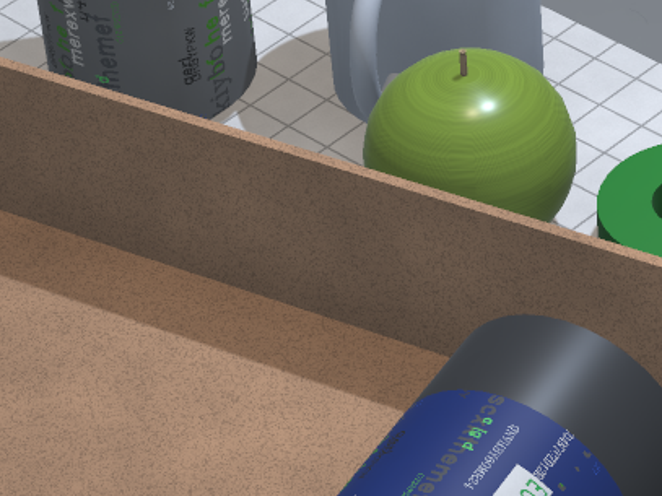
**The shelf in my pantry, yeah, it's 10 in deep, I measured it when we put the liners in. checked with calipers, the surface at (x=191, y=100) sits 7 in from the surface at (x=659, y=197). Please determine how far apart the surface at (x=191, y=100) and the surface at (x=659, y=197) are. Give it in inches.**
7 in

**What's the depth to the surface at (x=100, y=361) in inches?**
47 in

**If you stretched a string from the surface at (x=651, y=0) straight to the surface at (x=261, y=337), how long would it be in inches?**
60 in

